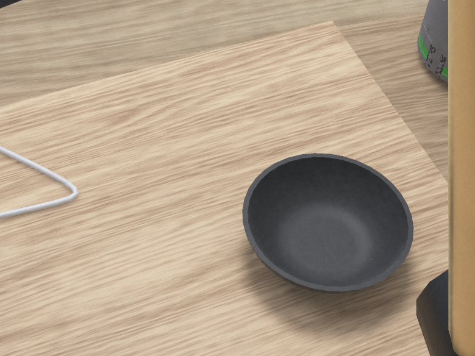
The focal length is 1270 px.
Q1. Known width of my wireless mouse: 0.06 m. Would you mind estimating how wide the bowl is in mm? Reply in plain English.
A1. The width across the bowl works out to 96 mm.

